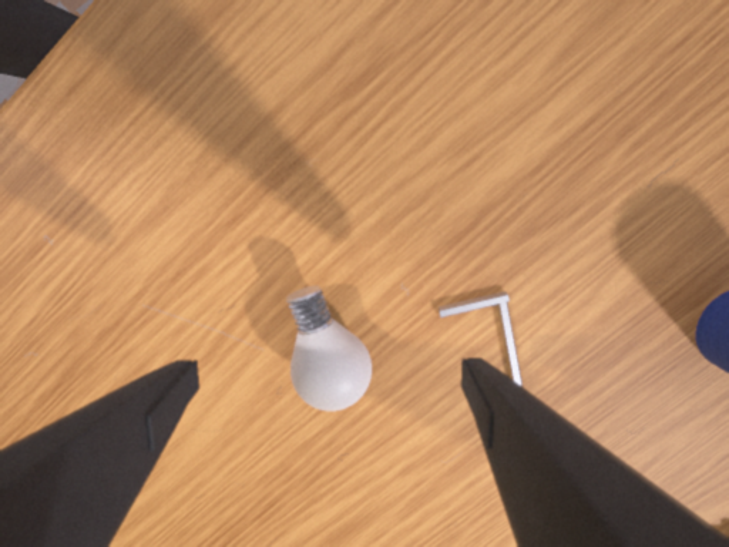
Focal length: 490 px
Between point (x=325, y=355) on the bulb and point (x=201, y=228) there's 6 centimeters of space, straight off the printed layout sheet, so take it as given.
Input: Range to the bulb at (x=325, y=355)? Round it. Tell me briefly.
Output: Depth: 15 centimeters.
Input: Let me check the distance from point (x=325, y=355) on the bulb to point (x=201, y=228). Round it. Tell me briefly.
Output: Straight line: 6 centimeters.
